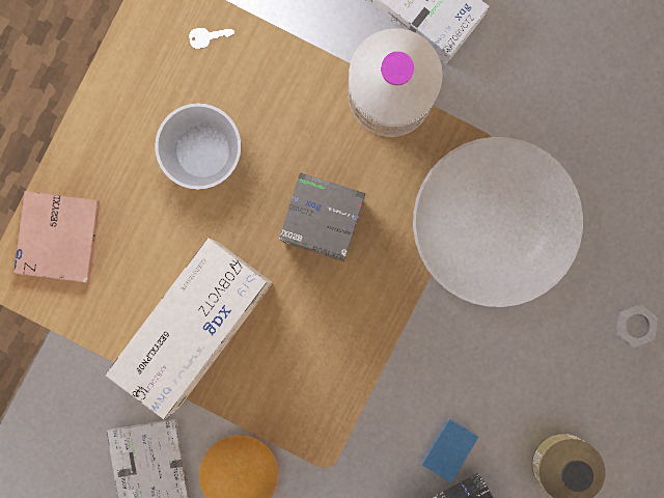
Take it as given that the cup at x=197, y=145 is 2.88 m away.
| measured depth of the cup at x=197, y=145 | 2.88 m. |
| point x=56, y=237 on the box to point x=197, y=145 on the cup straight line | 0.19 m. |
